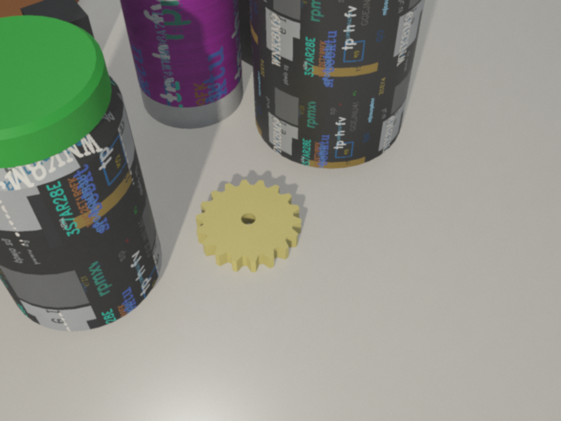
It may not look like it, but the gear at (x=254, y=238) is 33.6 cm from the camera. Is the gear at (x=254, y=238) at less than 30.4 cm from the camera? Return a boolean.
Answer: False
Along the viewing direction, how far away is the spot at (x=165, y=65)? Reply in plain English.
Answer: The camera is 36.4 cm from the spot at (x=165, y=65).
